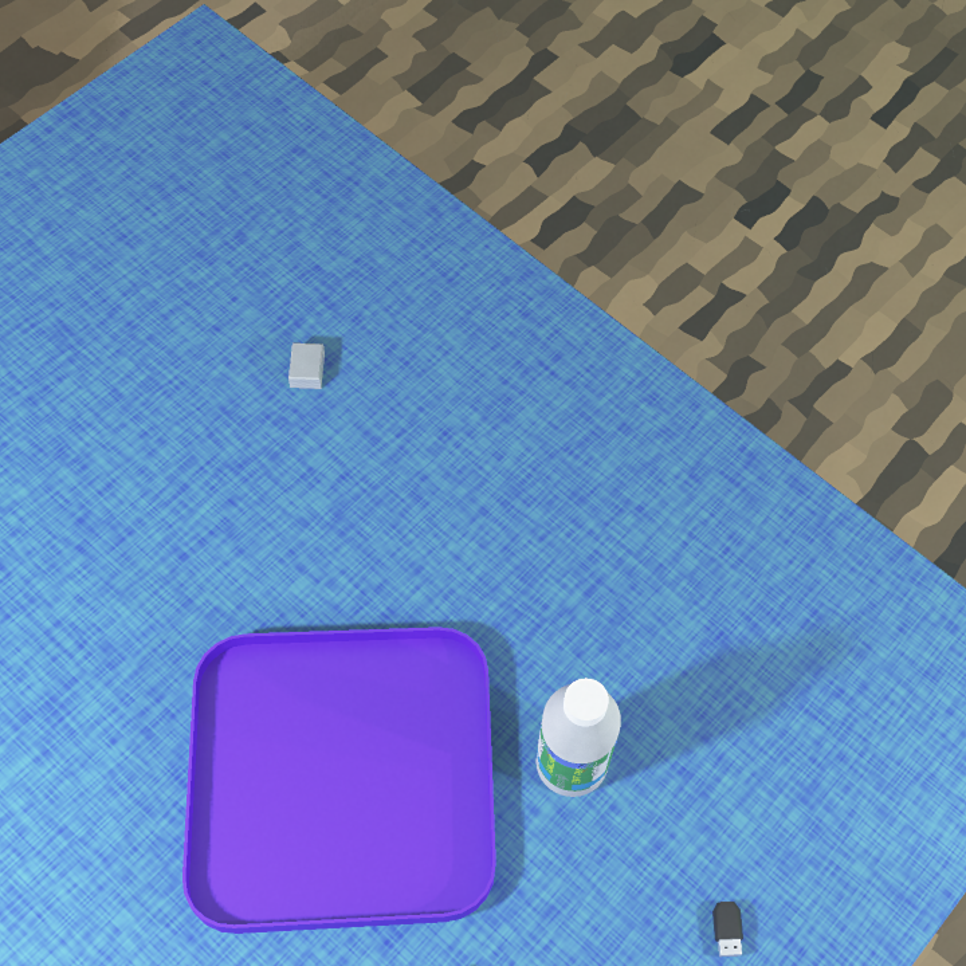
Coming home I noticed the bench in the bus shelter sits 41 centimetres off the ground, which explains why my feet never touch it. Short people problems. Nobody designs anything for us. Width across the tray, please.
22.3 centimetres

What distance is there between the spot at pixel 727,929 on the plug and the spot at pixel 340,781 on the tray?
30.6 centimetres

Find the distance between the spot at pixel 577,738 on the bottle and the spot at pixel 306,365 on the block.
42.8 centimetres

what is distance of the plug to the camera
110 centimetres

